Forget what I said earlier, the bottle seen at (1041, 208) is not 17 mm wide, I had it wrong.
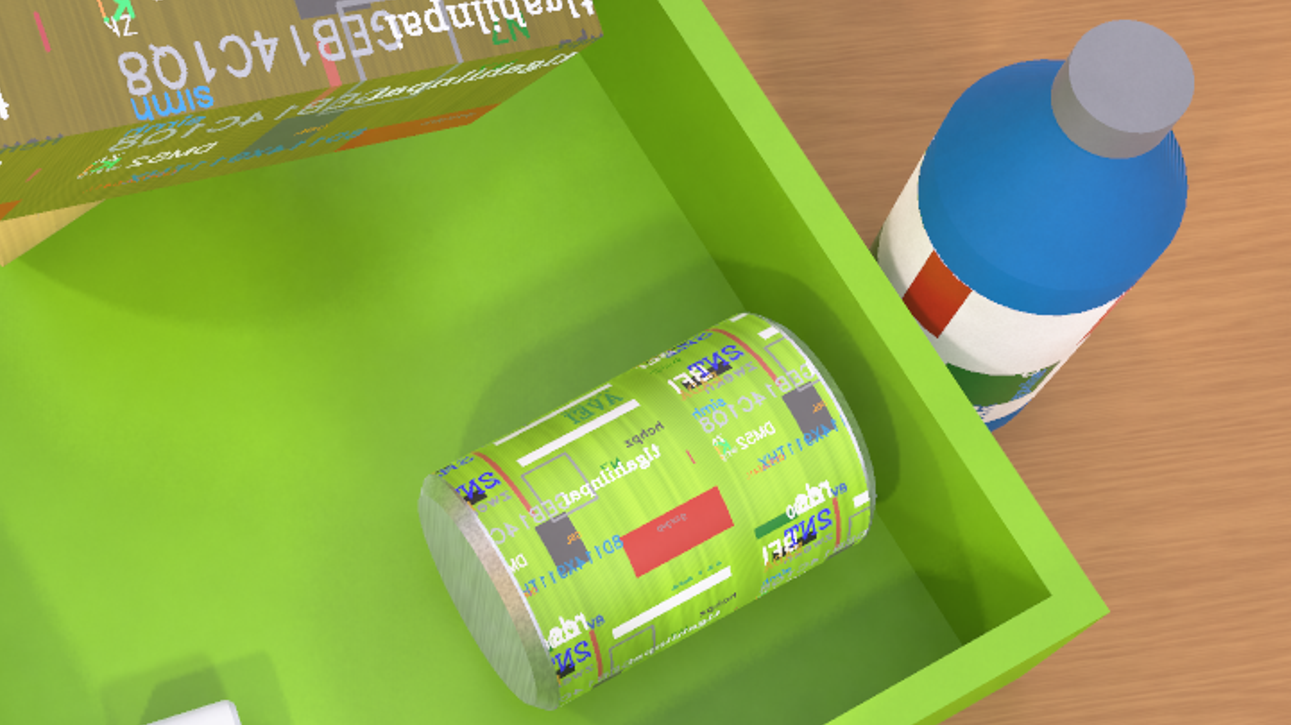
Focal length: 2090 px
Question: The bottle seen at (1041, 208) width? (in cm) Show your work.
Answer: Depth ~ 53.7 cm
Edge pixels: (948, 115), (1134, 282)
Apparent size = sqrt((1134 - 948)**2 + (282 - 115)**2) = 250 px
True size = depth * apparent size / focal length = 53.7 * 250 / 2090 = 6.4 cm
